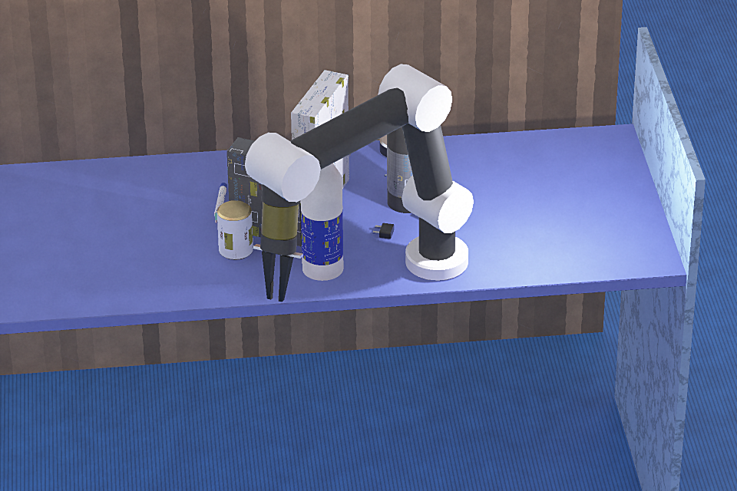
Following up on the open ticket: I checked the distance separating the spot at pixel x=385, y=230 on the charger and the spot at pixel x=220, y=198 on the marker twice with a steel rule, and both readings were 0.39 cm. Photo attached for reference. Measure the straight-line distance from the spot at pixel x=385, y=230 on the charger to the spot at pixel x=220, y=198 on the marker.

About 0.39 metres, going by the photo. Is 0.39 cm a typo?

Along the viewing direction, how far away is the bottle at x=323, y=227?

about 5.41 metres

